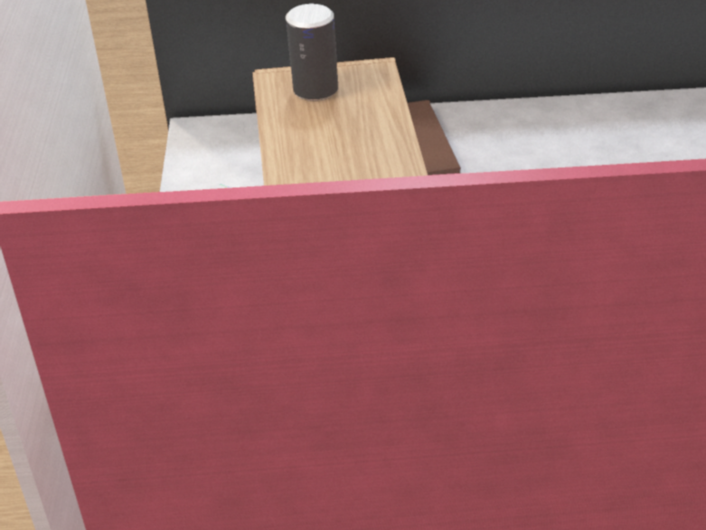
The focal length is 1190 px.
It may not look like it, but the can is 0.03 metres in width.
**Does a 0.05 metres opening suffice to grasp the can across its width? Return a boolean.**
true

